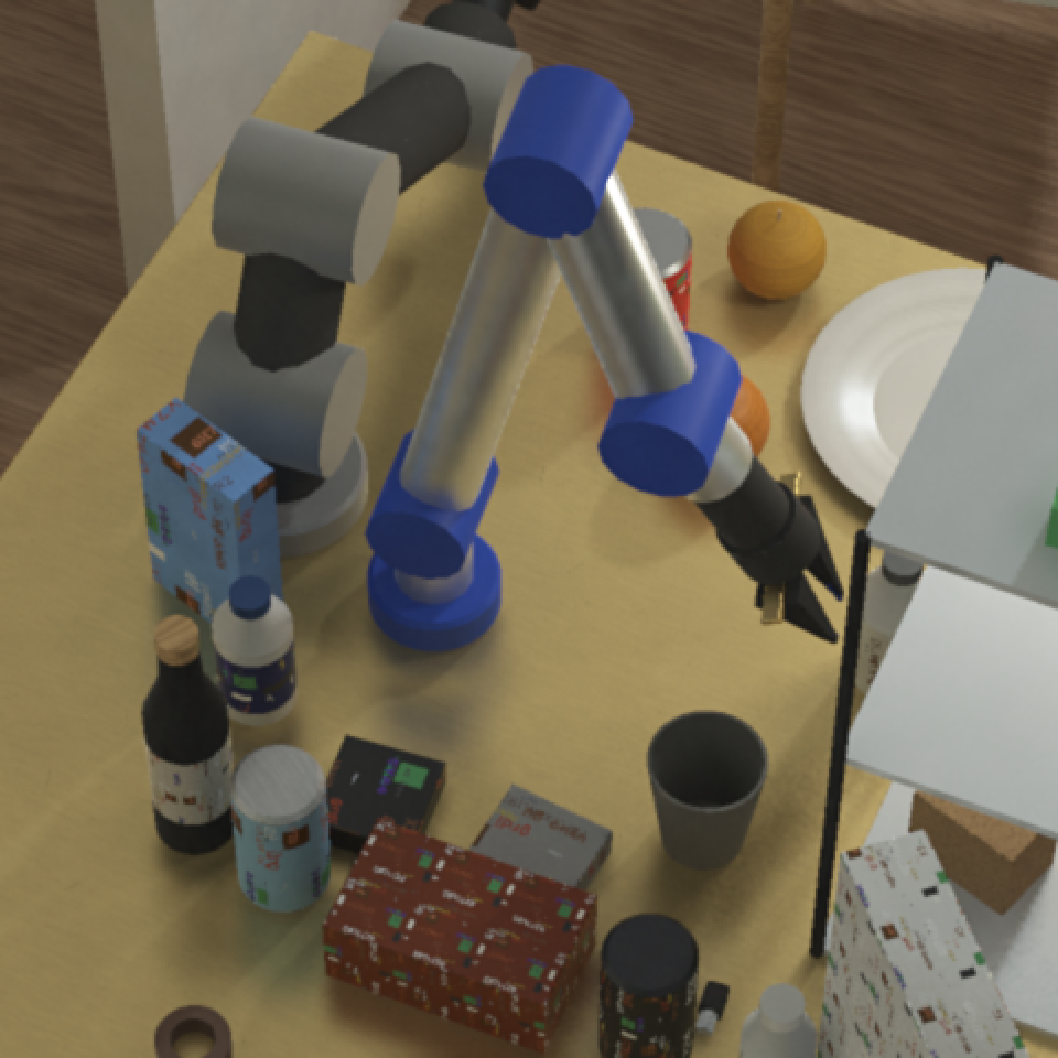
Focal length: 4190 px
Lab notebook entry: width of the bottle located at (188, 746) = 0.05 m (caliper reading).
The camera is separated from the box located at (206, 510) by 2.67 m.
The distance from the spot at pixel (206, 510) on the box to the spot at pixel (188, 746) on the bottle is 0.18 m.
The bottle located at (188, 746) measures 0.05 m across.
